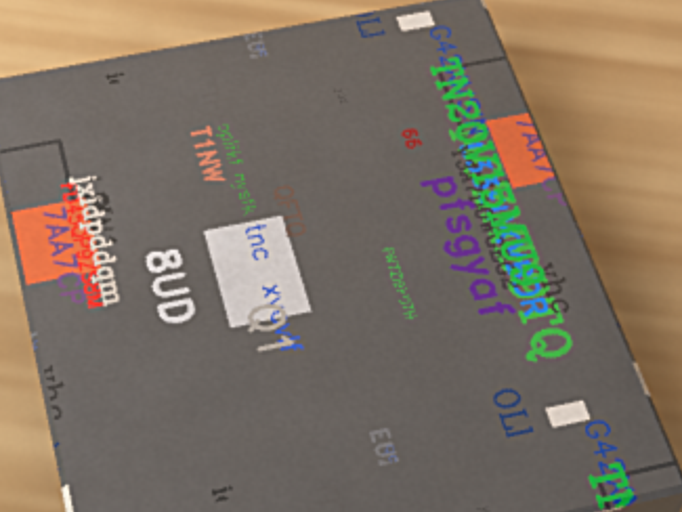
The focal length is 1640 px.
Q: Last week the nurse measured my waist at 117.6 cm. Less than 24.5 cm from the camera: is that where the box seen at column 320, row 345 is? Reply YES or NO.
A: YES.
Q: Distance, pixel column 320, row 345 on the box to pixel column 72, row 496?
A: I get 3.7 cm.
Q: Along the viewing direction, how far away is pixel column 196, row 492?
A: 19.7 cm, roughly.
